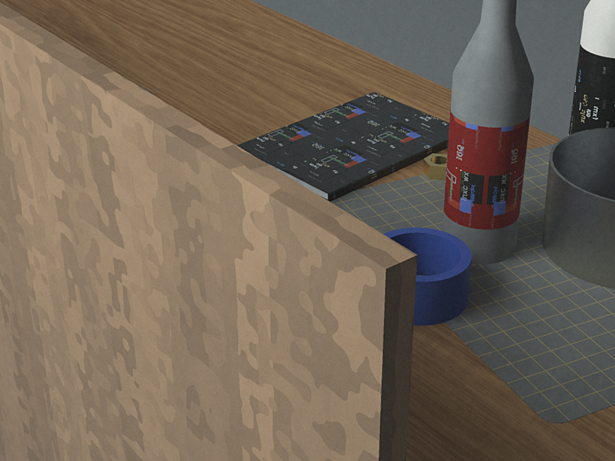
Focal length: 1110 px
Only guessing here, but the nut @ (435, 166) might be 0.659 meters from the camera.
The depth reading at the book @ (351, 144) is 1.307 meters.
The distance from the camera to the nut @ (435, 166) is 1.245 meters.
